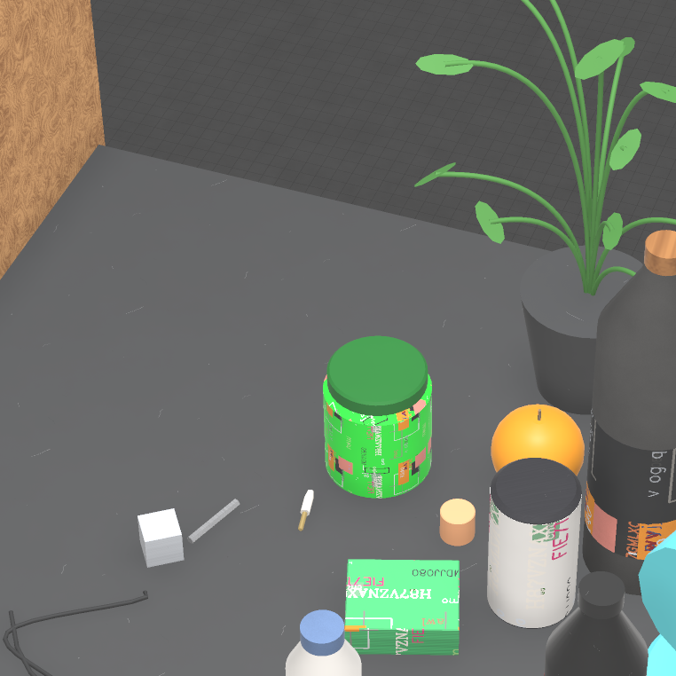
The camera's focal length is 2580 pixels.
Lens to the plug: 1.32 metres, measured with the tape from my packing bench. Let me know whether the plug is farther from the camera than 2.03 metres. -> no
